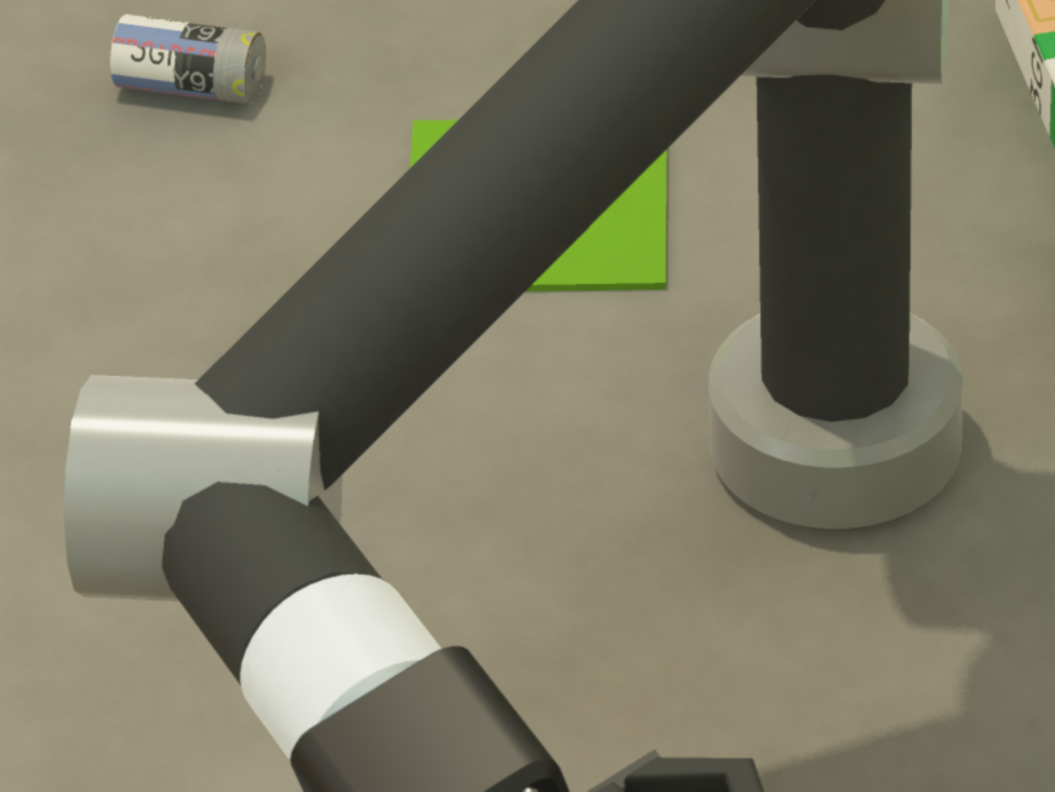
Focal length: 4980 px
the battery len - 5 cm.
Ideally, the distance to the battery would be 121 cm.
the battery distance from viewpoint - 176 cm.
